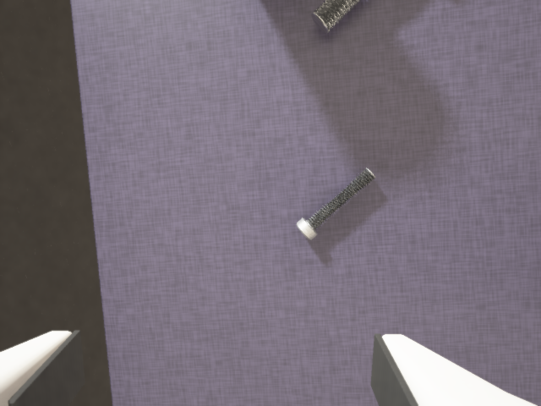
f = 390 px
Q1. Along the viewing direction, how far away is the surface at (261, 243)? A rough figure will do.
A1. 33 cm

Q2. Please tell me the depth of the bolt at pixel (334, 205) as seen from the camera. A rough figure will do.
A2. 31 cm

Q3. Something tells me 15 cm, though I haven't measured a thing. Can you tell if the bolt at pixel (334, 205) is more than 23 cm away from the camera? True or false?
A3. true

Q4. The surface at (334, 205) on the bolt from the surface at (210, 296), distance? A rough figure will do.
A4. 14 cm

